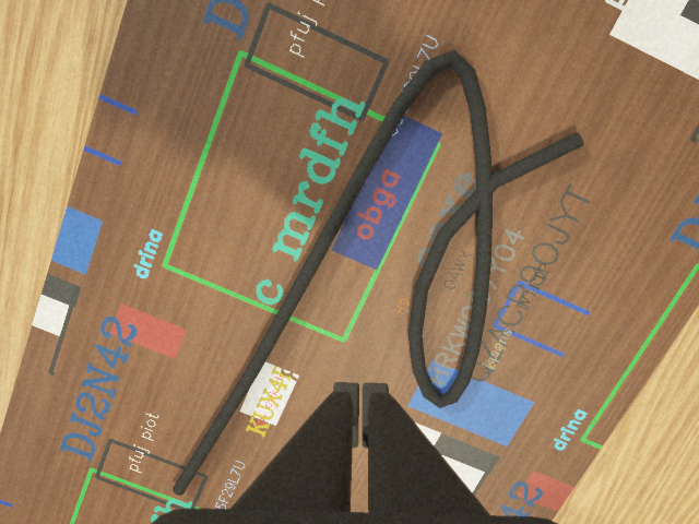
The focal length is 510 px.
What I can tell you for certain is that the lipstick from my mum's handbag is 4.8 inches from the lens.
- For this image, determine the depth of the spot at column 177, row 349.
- 8.8 inches
